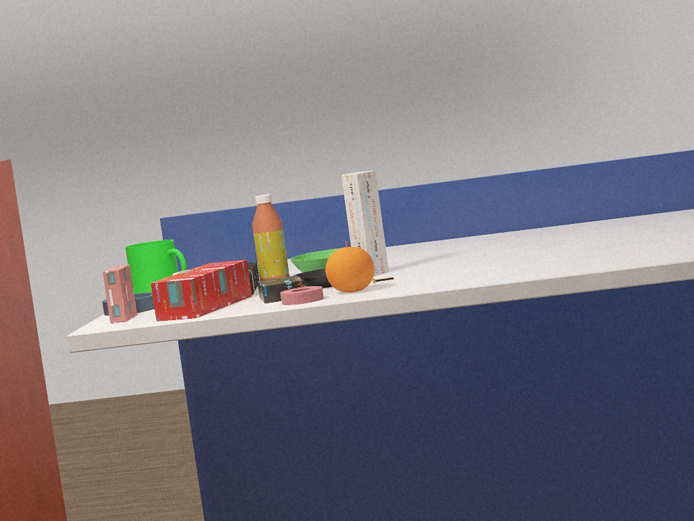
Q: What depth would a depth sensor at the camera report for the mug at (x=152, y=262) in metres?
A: 3.34 m.
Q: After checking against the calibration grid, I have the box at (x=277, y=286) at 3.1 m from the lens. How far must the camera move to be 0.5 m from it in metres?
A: Going by the figure you gave, it's 2.6 m.
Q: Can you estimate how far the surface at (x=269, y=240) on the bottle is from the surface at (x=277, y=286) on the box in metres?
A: 0.27 m
